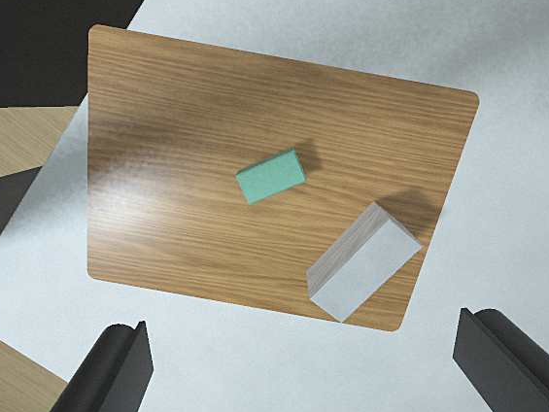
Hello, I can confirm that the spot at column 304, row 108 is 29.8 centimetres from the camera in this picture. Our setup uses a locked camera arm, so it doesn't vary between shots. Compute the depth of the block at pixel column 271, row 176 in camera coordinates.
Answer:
29.1 centimetres
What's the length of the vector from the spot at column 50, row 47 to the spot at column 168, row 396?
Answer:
81.9 centimetres
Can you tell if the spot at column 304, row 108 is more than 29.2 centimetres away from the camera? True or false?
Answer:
true
